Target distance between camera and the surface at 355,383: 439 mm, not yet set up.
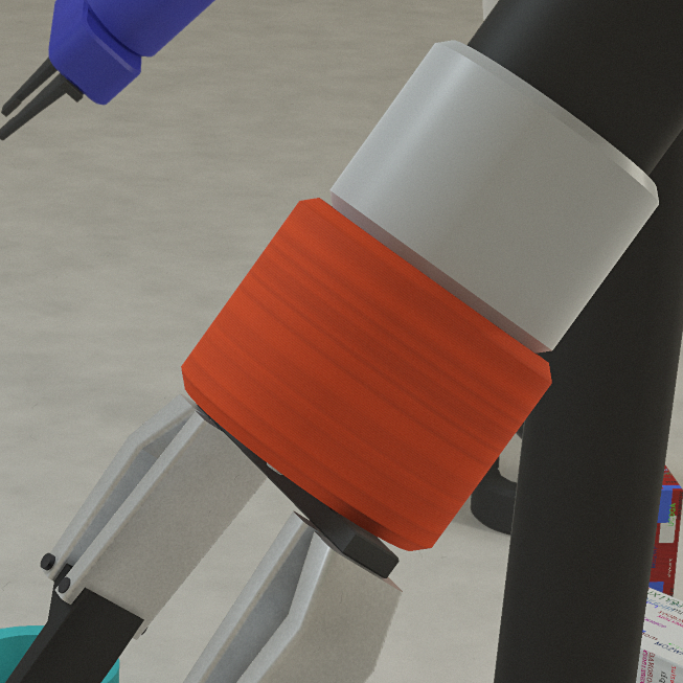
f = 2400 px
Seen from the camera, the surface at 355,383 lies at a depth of 557 mm.
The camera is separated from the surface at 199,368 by 578 mm.
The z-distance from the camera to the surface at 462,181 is 560 mm.
